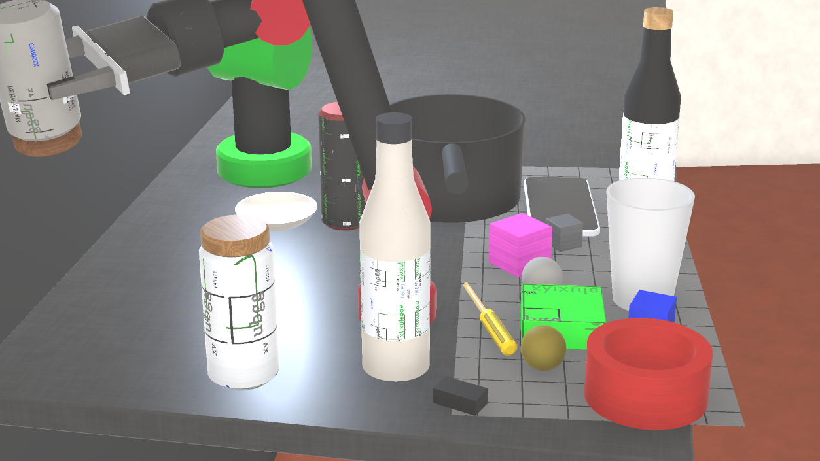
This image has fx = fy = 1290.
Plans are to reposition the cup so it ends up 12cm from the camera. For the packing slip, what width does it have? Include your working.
Distance ≈ 120.7 cm
Edge pixels: (609, 245), (685, 240)
Size in pixels = sqrt((685 - 609)^2 + (245 - 240)^2) = 76 px
Real size = distance * size in pixels / focal length = 120.7 * 76 / 1290 = 7.1 cm
